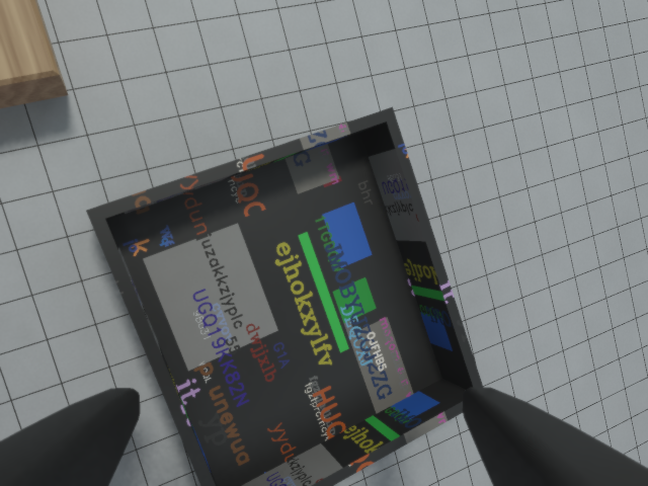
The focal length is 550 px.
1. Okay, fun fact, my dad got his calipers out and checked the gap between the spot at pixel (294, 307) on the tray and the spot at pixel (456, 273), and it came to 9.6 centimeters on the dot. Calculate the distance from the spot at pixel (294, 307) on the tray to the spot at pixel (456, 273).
9.6 centimeters.
